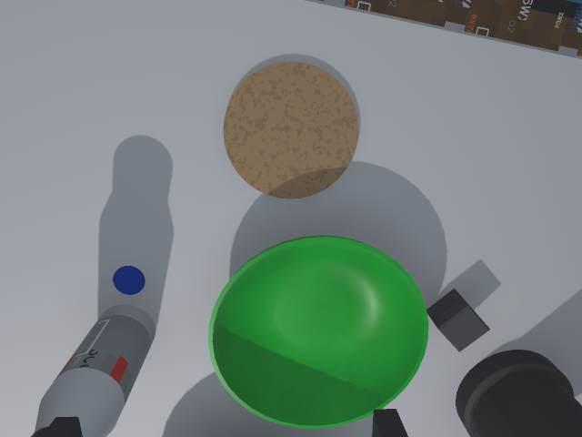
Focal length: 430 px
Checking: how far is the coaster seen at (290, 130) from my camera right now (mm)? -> Approx. 280 millimeters.
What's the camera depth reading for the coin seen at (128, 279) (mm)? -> Approx. 309 millimeters.
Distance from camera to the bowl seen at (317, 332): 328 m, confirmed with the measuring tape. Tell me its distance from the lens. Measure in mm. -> It looks closer to 328 millimeters, so I'd double-check that 328 m.
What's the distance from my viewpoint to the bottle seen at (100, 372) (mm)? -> Approx. 247 millimeters.
